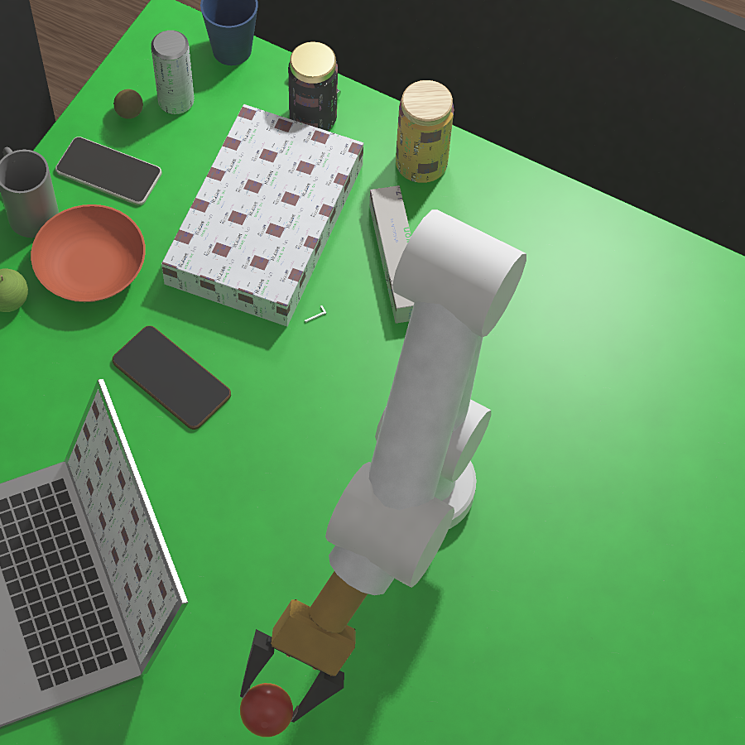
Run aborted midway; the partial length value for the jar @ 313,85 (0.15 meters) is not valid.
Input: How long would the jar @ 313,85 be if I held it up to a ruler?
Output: 0.12 meters
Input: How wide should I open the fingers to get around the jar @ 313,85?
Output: 0.07 meters
